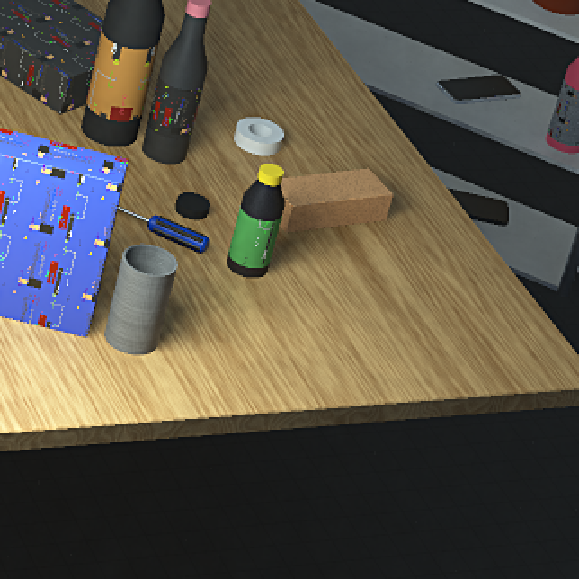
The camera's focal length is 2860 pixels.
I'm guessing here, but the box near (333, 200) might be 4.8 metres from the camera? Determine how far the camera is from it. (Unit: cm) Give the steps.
True size: about 7.0 cm
Edges: (332, 174), (338, 226)
Apparent size = sqrt((338 - 332)^2 + (226 - 174)^2) = 52 px
Distance from the camera = focal length * true size / apparent size = 2860 * 7.0 / 52 = 385.0 cm
